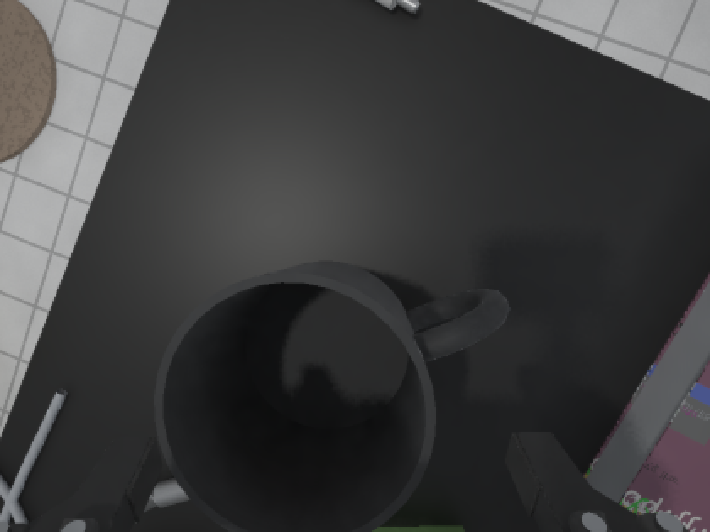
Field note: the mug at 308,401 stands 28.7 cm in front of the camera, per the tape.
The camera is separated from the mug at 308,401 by 28.7 cm.
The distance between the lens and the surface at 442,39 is 27.7 cm.
